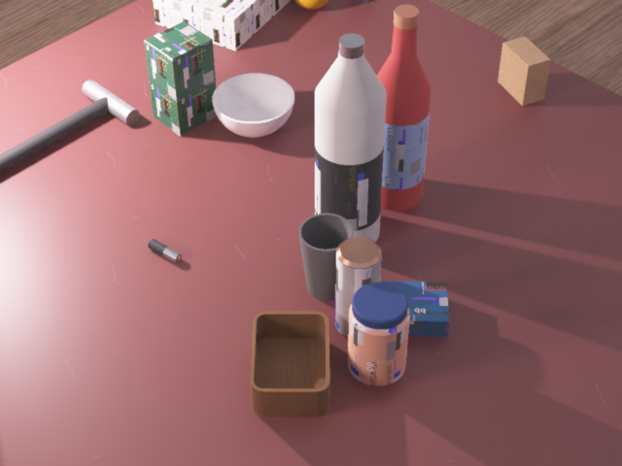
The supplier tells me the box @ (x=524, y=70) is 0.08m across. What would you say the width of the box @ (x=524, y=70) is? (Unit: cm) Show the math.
Physical span = 8.0 cm, as given
There's nothing to calculate: the width is 8.0 cm.
